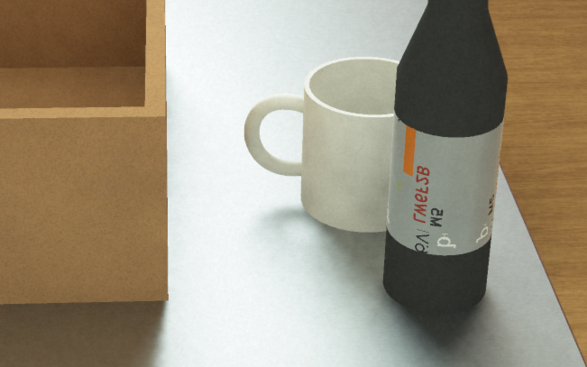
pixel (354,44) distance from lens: 118.5 centimetres
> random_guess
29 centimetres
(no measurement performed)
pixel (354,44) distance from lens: 118.5 centimetres
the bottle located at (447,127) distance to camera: 82.8 centimetres
